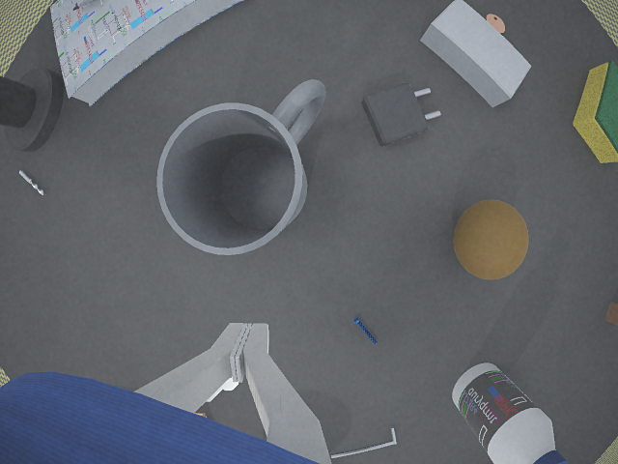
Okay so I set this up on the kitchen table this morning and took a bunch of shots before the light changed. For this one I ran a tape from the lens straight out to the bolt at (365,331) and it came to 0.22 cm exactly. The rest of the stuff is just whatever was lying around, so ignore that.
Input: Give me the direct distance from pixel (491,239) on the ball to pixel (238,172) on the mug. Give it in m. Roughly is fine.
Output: 0.18 meters
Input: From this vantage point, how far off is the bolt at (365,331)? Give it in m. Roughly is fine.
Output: It looks closer to 0.22 meters, so I'd double-check that 0.22 cm.
